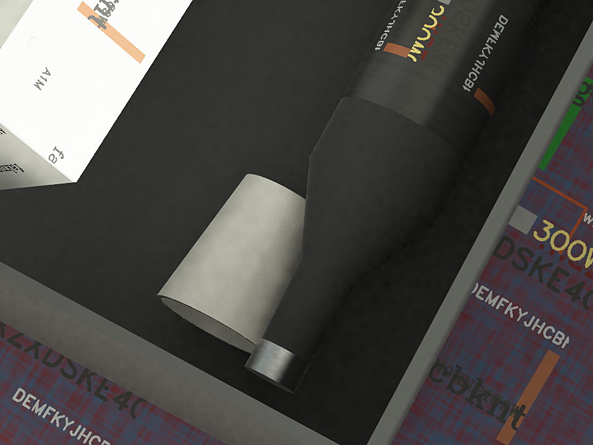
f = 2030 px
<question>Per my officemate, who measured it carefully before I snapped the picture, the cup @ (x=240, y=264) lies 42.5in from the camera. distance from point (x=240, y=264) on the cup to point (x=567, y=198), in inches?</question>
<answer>Straight line: 8in.</answer>
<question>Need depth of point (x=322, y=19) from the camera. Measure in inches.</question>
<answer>46.3in.</answer>
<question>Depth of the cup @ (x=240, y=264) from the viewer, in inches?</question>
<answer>It's 42.5in away.</answer>
